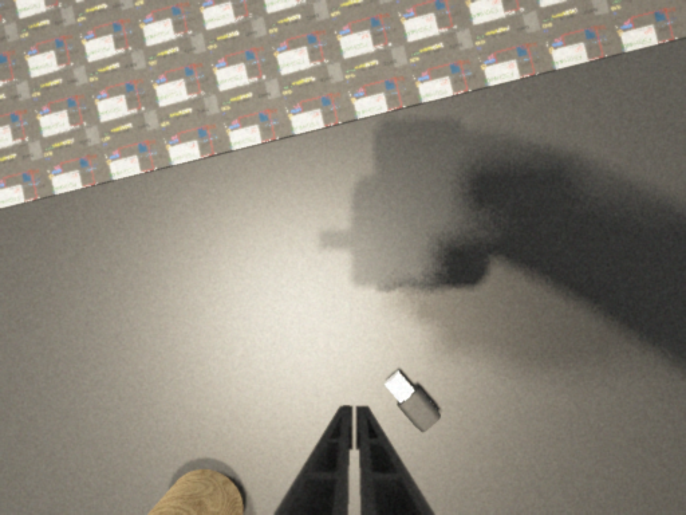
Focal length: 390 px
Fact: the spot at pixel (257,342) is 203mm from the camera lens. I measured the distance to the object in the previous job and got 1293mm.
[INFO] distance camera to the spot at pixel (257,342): 203mm.
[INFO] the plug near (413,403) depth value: 188mm.
